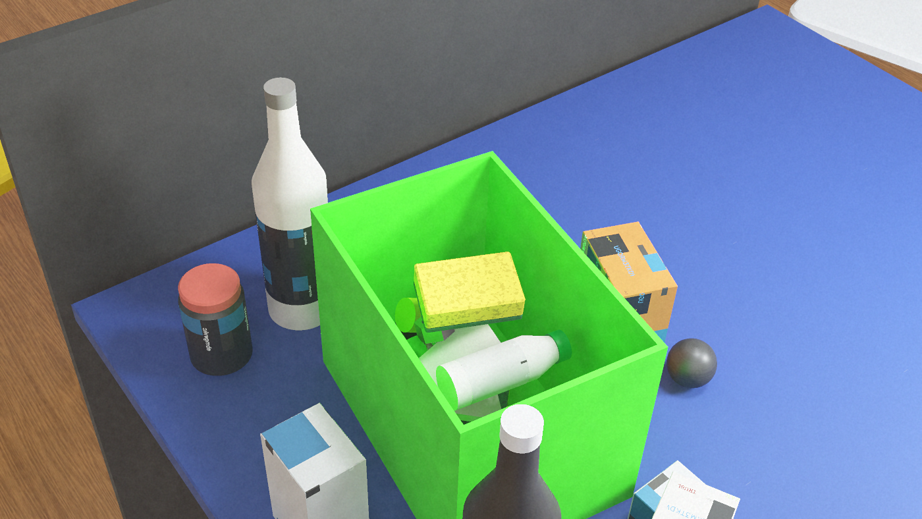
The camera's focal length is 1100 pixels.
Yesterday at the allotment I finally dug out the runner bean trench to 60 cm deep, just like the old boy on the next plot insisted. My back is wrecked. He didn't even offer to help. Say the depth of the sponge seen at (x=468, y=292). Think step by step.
Real span ≈ 9.8 cm
Edge pixels: (417, 299), (520, 284)
Apparent span = √((520 − 417)² + (299 − 284)²) = 104 px
Depth = focal length × real span ÷ apparent span = 1100 × 9.8 ÷ 104 = 103.7 cm
